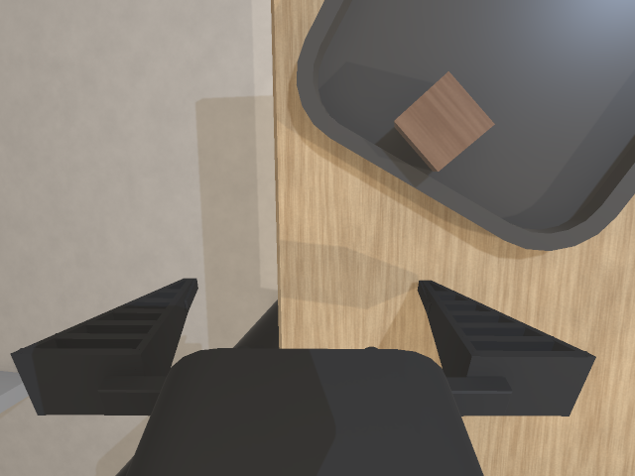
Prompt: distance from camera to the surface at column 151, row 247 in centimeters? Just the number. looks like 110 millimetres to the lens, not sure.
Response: 108.9

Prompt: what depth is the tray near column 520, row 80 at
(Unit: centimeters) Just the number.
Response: 15.2

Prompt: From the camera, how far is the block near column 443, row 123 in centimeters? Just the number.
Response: 13.8

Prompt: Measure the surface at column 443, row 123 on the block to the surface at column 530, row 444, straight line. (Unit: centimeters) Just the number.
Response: 14.4

